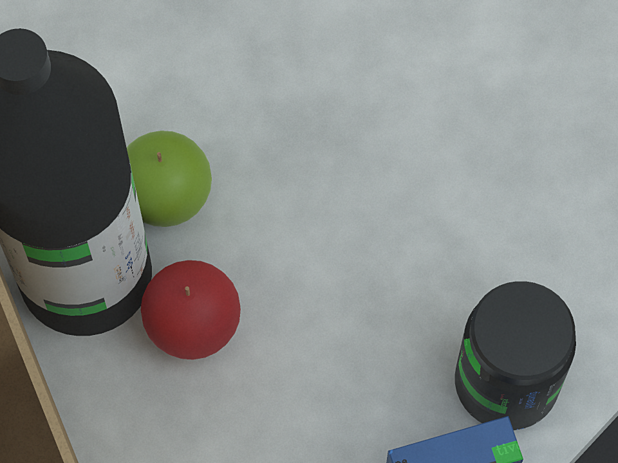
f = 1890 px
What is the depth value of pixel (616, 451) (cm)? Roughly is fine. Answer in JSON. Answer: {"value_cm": 201}
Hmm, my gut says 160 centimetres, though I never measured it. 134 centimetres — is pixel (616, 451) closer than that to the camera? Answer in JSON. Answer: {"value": false}
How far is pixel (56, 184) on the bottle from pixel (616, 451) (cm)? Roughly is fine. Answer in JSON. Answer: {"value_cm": 113}
